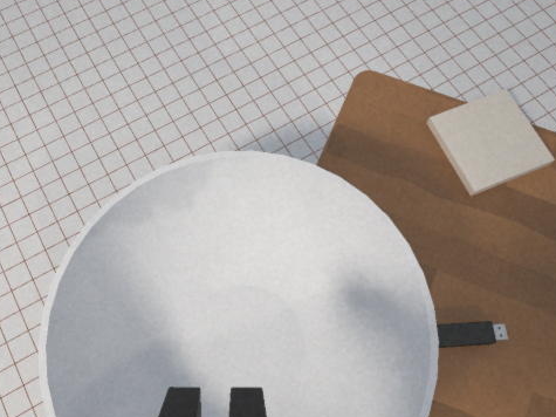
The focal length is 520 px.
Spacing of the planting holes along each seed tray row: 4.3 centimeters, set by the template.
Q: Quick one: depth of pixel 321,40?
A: 33.1 centimeters
